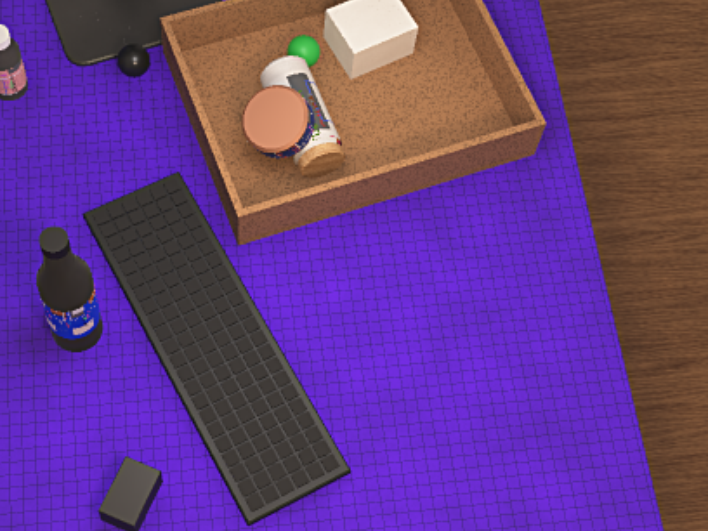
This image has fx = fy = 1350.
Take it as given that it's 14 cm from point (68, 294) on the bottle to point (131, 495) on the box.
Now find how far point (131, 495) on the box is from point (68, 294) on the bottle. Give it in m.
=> 0.14 m
